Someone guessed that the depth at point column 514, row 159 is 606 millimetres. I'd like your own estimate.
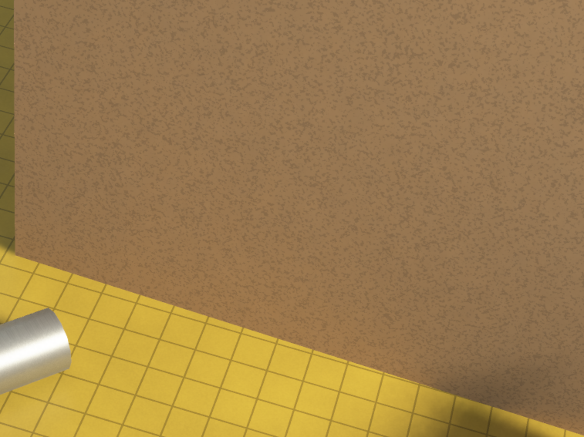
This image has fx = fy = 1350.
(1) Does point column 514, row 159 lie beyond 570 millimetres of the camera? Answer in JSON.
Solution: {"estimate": false}
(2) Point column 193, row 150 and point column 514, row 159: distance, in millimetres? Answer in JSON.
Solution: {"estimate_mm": 125}
